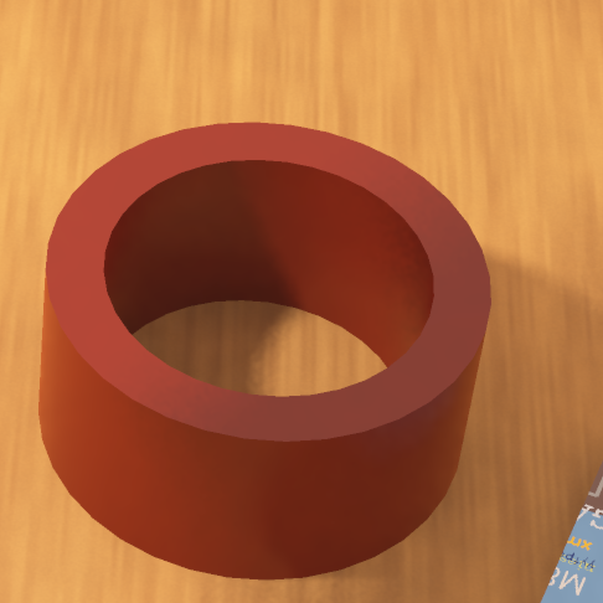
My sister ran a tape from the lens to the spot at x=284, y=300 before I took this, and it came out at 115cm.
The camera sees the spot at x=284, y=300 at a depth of 115cm.
